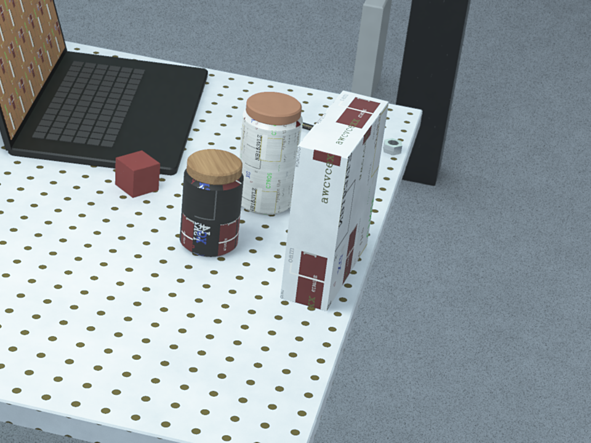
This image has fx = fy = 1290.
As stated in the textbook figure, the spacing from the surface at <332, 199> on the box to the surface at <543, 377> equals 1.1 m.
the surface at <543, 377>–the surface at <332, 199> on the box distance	1.1 m.
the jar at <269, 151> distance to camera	1.47 m.
